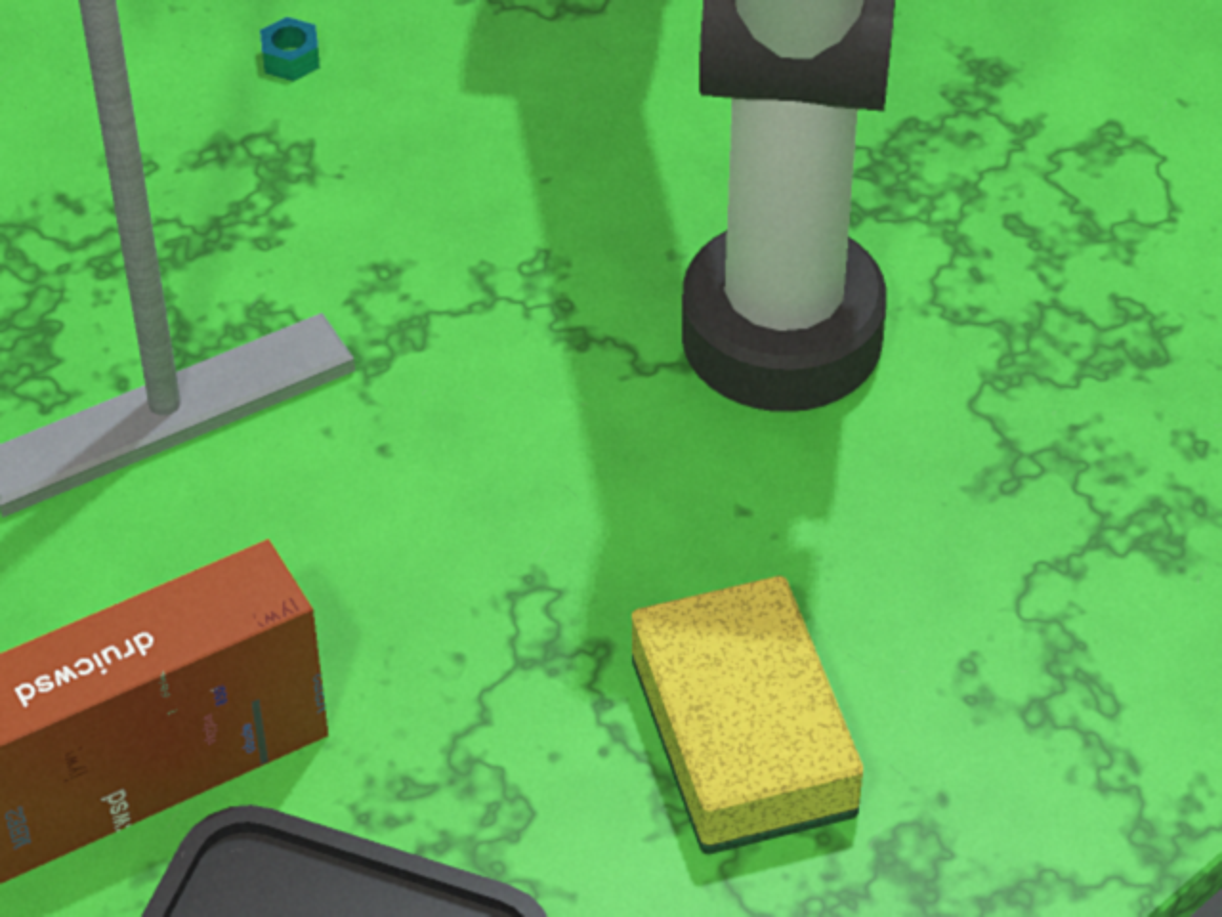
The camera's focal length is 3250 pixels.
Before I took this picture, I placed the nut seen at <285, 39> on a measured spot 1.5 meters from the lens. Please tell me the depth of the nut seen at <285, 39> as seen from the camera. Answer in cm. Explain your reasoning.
Depth ≈ 150.0 cm (your figure)
So the depth is 150.0 cm.
